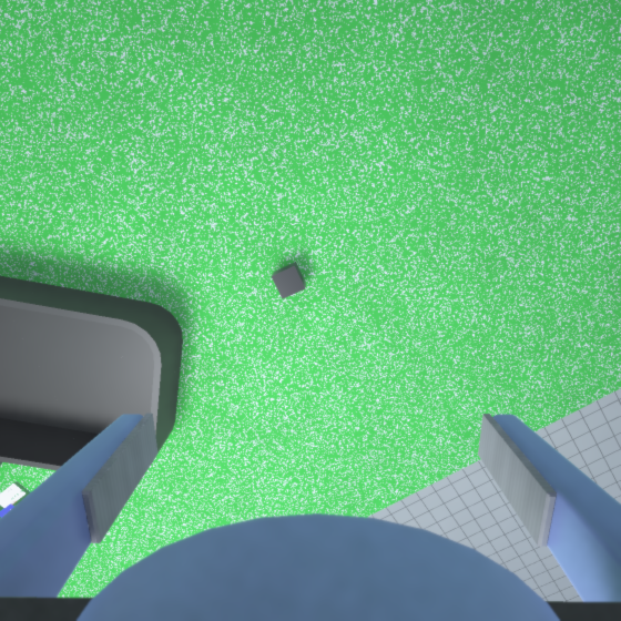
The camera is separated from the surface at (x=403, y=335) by 42.7 cm.
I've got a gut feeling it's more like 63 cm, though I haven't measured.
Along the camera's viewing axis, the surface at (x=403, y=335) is 42.7 cm out.
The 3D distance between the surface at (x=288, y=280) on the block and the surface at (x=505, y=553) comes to 143.3 cm.
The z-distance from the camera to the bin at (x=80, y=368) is 44 cm.
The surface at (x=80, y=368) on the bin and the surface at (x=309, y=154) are 35 cm apart.
